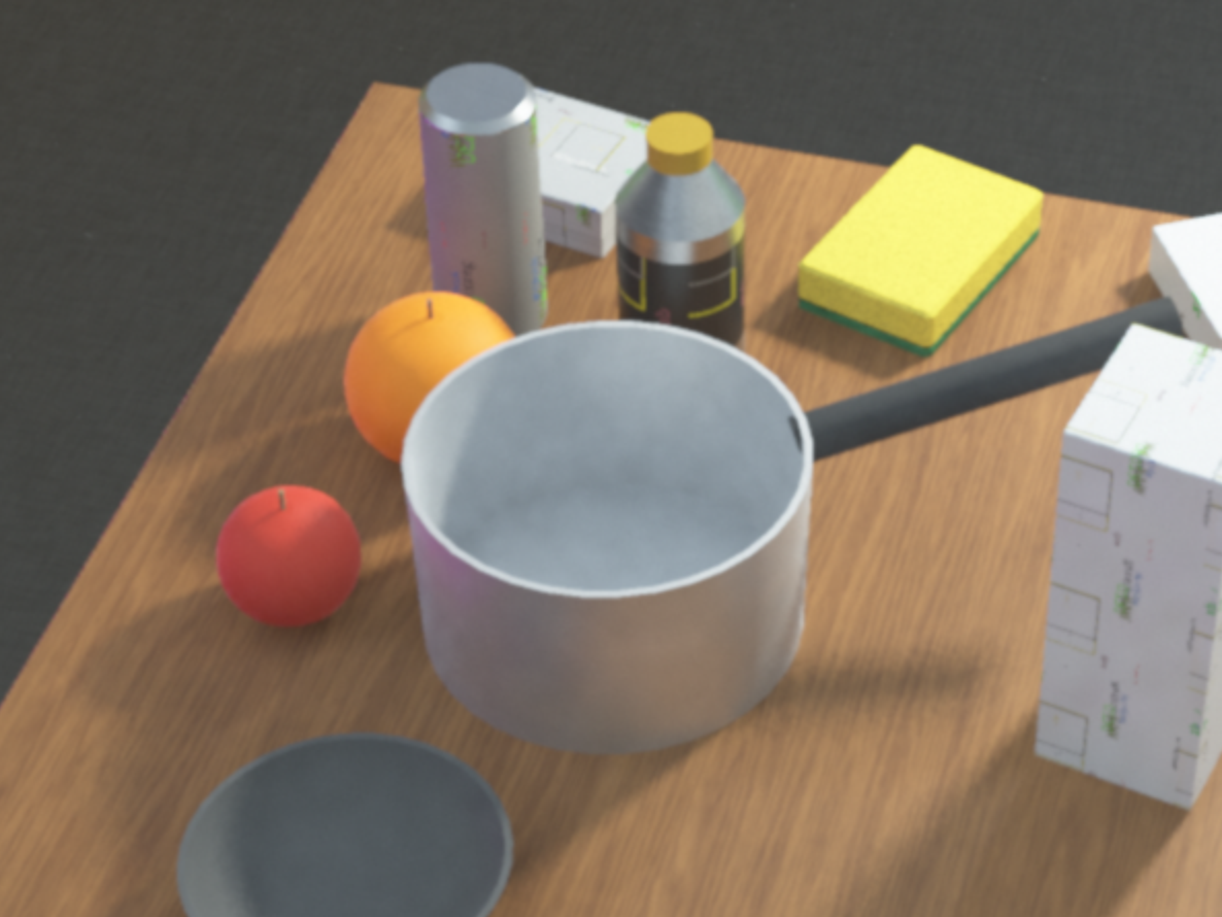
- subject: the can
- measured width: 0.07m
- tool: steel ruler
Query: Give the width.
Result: The answer is 0.07m.
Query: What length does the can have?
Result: 0.15m end to end.
